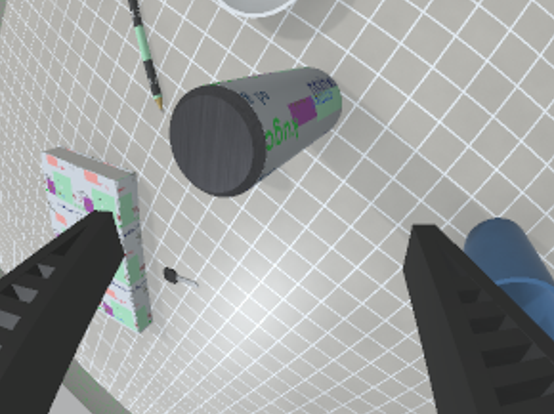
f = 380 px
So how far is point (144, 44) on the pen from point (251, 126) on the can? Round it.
I'd say 0.22 meters.

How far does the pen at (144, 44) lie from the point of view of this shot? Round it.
It's about 0.31 meters away.

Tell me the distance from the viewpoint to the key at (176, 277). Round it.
Its depth is about 0.42 meters.

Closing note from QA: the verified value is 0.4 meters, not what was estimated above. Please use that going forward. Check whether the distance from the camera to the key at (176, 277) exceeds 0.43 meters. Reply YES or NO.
NO

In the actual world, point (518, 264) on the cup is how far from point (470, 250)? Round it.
Straight line: 0.05 meters.

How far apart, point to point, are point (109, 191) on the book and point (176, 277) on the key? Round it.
It comes to 0.11 meters.

